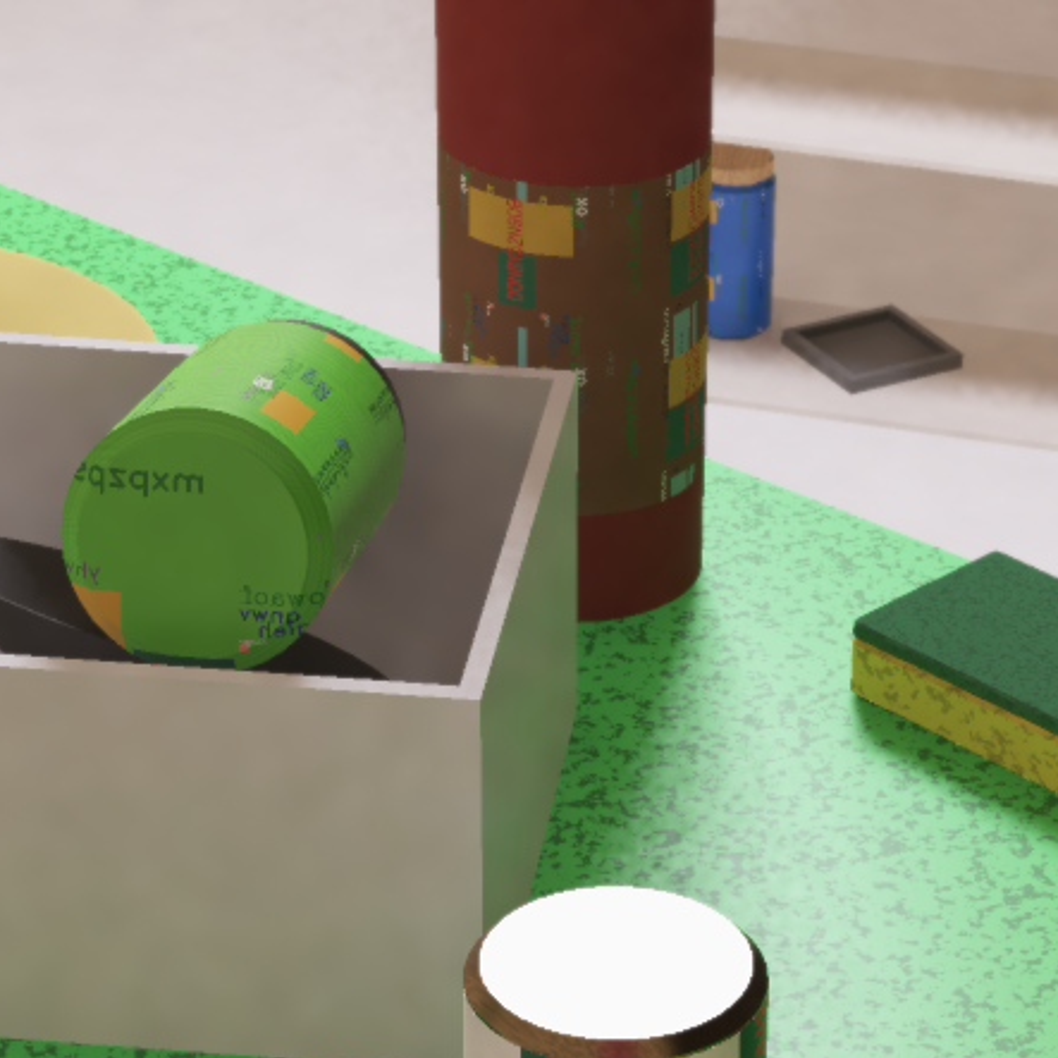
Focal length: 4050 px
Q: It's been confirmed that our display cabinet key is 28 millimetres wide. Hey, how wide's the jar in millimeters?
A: The jar: about 71 millimetres.
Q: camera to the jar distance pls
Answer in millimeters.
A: It's about 1080 millimetres away.
